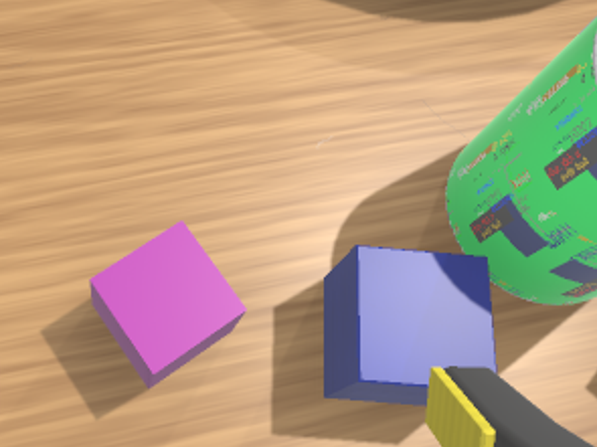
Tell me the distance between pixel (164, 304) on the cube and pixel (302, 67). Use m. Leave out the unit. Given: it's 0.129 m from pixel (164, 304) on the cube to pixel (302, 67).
0.129

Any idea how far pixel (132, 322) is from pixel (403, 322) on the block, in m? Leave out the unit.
0.085

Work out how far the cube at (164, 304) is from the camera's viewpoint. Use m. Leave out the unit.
0.248

